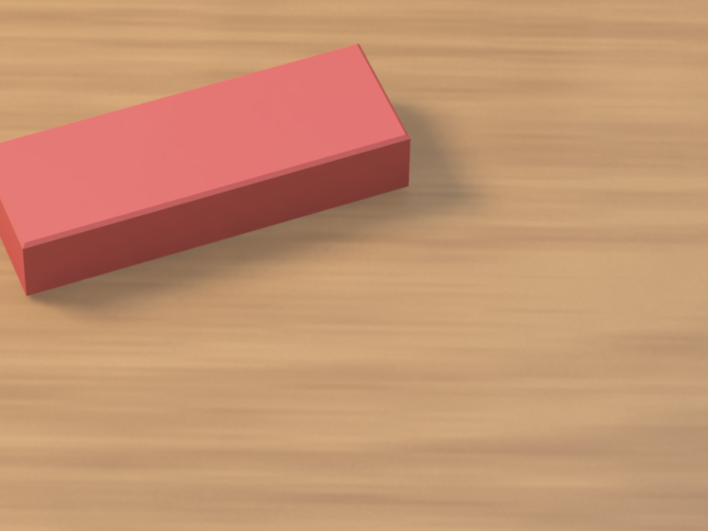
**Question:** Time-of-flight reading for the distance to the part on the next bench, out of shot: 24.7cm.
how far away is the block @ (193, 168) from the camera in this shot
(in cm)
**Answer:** ~78.2 centimetres.

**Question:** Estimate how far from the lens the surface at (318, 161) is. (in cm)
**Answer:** ~78.4 centimetres.

